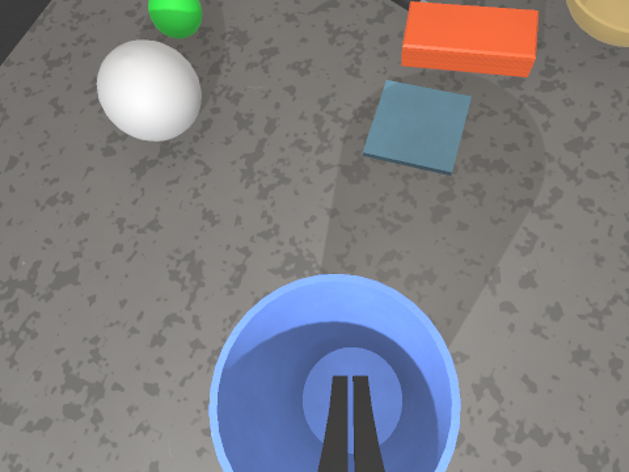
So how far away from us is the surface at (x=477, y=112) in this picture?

32 centimeters.

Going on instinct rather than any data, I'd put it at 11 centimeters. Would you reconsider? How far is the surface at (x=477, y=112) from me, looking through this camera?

32 centimeters.

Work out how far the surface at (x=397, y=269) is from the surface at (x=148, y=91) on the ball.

19 centimeters.

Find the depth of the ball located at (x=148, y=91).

30 centimeters.

